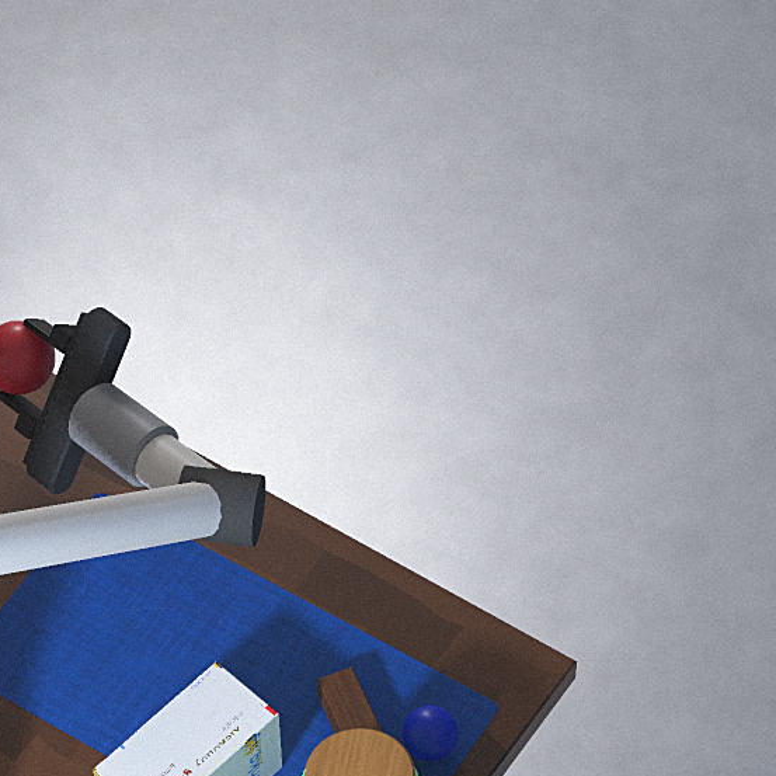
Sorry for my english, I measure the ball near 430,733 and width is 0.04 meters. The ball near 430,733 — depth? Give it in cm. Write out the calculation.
Real span ≈ 4.0 cm (given)
Edges: (403, 733), (458, 733)
Apparent span = 458 - 403 = 55 px
Focal length ≈ 3010 px
Distance = focal length × real span / apparent span = 3010 × 4.0 / 55 = 218.9 cm
